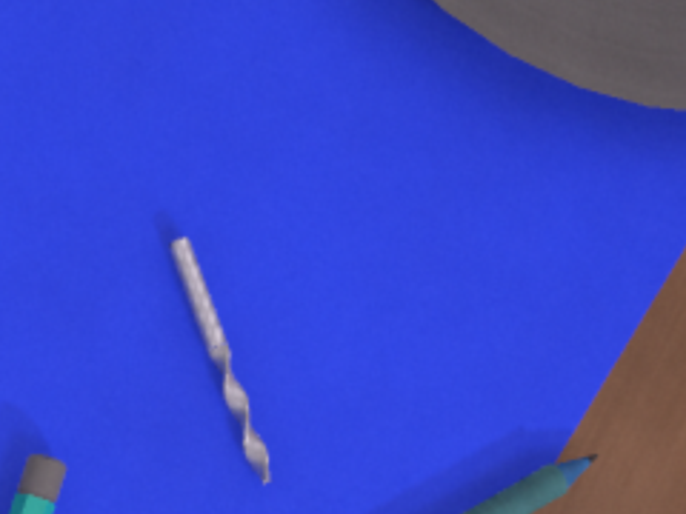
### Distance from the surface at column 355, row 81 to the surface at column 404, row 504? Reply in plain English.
The 3D distance between the surface at column 404, row 504 and the surface at column 355, row 81 comes to 4.7 inches.

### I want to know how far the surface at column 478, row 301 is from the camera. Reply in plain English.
The surface at column 478, row 301 has a depth from the camera of 16.5 inches.

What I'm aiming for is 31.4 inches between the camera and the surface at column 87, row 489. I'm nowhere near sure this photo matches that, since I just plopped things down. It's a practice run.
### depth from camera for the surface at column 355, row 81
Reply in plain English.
In camera coordinates, the surface at column 355, row 81 has a depth of 16.7 inches.

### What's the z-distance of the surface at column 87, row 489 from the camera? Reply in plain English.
Measured from the camera, the surface at column 87, row 489 is 14.5 inches away.

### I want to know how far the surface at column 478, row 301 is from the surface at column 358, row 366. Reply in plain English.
The distance from the surface at column 478, row 301 to the surface at column 358, row 366 is 1.6 inches.

